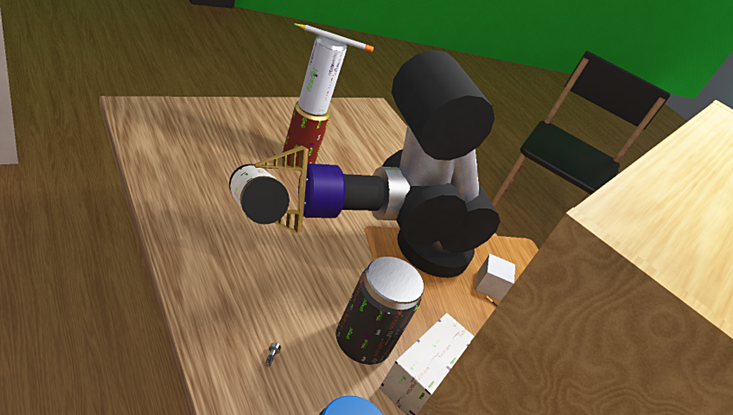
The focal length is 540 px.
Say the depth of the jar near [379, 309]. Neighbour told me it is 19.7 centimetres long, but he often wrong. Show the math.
Real span: about 15.2 cm
Edges: (355, 359), (404, 261)
Apparent span = sqrt((404 - 355)^2 + (359 - 261)^2) = 110 px
Depth = focal length * real span / apparent span = 540 * 15.2 / 110 = 74.6 cm
